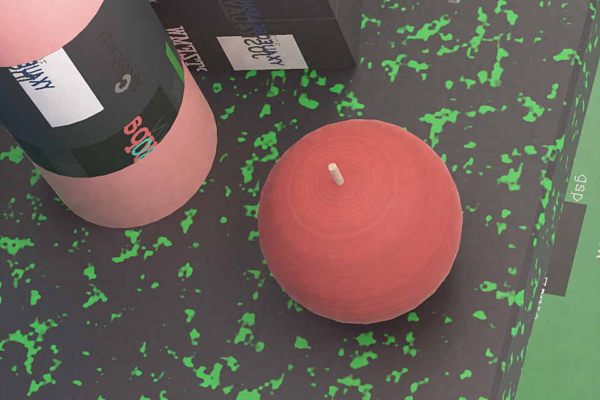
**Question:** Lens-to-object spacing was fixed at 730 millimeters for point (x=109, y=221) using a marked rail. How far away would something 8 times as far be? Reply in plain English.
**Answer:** That would be 5840 millimeters.

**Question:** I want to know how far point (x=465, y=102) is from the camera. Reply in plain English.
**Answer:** The camera is 724 millimeters from point (x=465, y=102).

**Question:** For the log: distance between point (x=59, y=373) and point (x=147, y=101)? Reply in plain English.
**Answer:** It comes to 103 millimeters.

